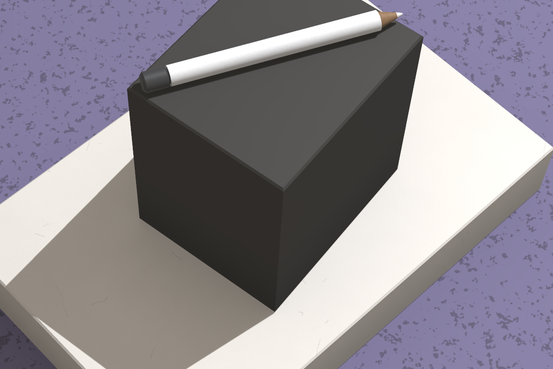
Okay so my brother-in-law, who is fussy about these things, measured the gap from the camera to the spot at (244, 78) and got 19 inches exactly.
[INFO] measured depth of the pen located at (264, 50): 19 inches.
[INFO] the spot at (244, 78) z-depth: 19 inches.
